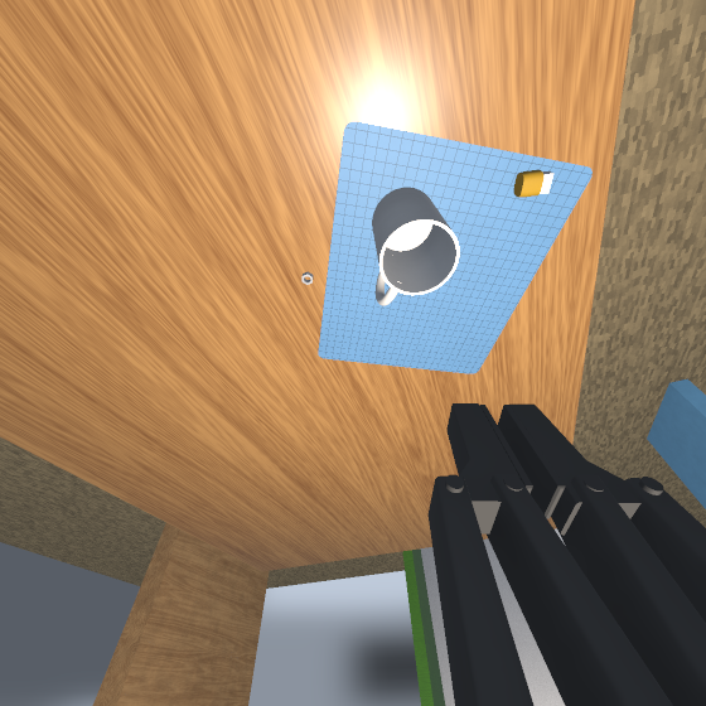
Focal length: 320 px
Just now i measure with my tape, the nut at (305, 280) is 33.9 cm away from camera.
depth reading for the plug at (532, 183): 26.8 cm.
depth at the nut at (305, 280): 33.9 cm.
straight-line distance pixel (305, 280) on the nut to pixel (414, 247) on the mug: 11.7 cm.
